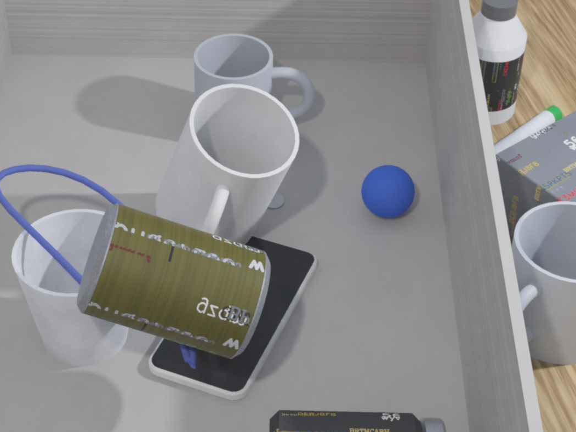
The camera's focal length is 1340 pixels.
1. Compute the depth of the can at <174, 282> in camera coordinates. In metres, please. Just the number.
0.831
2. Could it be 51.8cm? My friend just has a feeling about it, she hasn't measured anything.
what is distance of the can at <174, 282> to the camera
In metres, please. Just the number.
0.831
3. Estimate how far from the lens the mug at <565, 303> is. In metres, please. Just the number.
0.935
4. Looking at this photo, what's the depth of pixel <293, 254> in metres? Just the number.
1.038
